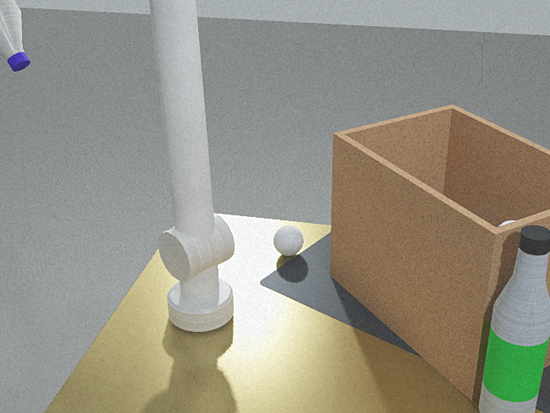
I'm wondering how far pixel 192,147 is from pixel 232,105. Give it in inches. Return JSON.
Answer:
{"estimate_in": 127.1}
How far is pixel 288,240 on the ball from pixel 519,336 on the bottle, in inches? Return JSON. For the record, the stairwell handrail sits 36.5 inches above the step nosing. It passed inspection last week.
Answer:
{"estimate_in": 16.8}
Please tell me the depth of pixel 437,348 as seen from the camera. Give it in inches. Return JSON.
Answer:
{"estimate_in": 36.1}
